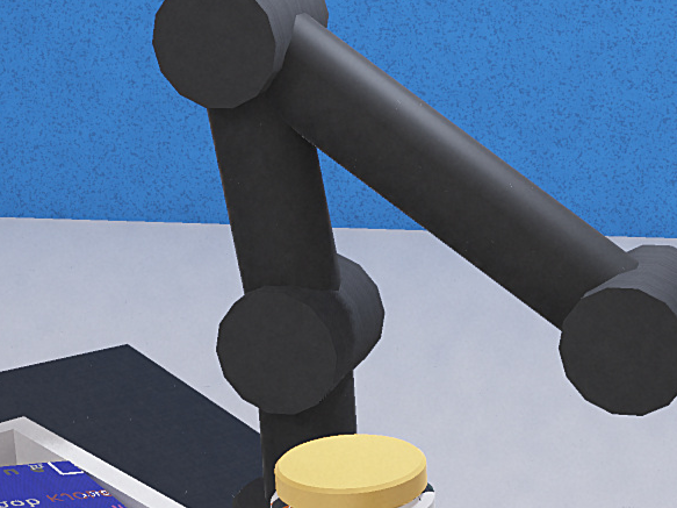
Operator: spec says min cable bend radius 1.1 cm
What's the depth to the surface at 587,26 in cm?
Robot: 430
